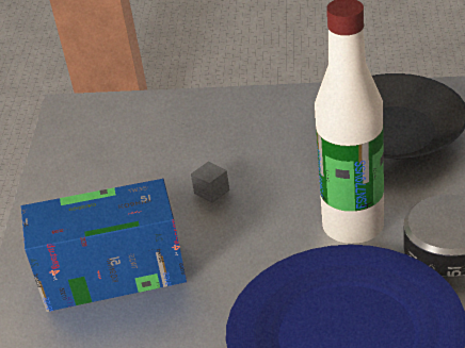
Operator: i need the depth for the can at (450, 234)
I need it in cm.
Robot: It's about 92.5cm away.
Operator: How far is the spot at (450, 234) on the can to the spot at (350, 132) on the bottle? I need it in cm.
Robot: About 13.2cm apart.
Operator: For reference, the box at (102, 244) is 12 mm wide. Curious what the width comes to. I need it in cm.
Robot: 12 mm can't be right. It looks like about 12.5cm.
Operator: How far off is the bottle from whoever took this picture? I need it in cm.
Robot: Looks like 87.8cm.
